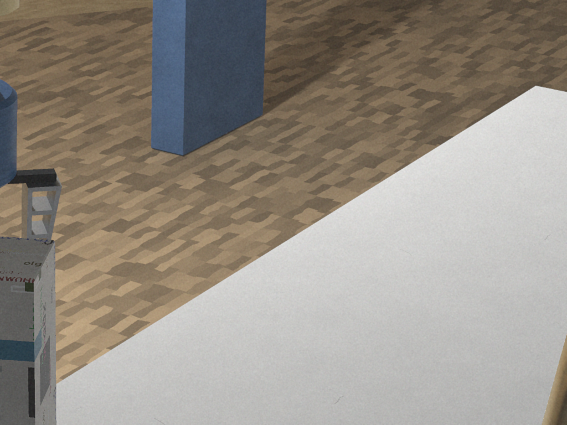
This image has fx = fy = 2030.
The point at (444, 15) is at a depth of 4.805 metres.
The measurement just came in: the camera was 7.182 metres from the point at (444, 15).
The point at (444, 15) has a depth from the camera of 7.182 metres.
